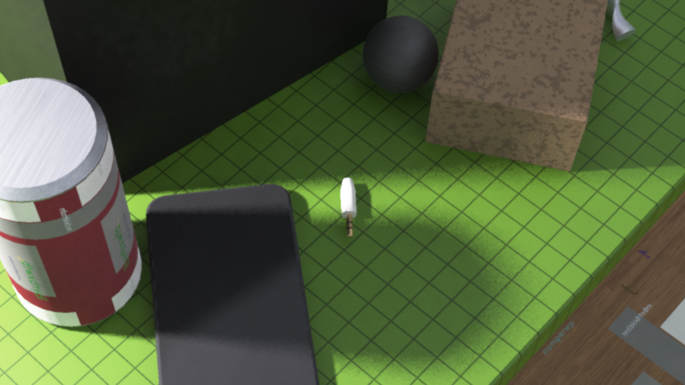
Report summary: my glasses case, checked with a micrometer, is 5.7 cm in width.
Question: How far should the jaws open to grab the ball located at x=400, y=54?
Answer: 4.2 cm.

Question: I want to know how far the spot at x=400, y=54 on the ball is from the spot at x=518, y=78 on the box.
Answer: 6.6 cm.

